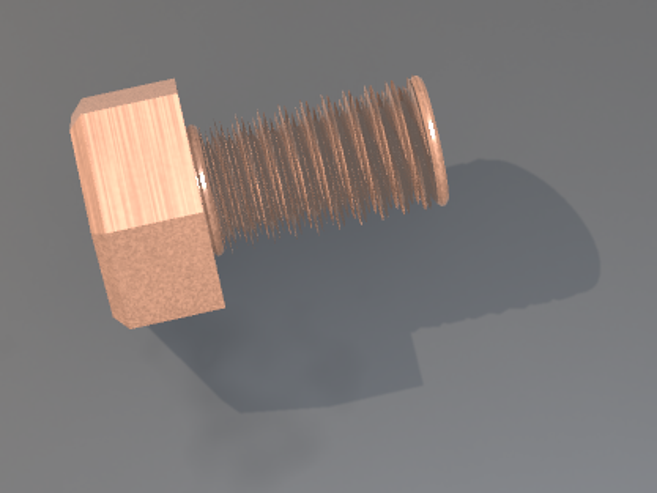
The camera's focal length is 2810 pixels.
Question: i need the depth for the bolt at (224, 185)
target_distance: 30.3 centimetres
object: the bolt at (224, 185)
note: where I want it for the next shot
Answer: ~39.7 centimetres.

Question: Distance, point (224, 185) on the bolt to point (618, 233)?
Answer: ~6.1 centimetres.

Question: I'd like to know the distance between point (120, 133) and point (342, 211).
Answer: ~3.4 centimetres.

